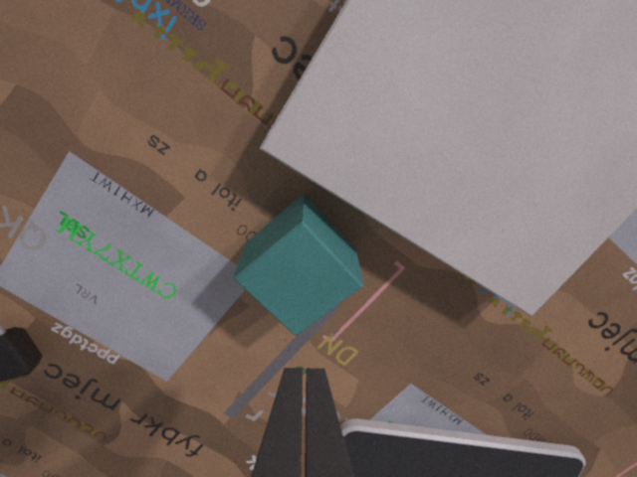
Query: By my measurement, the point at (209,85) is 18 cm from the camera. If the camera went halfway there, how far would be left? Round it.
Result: 9 cm
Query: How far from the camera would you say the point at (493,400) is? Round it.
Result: 25 cm
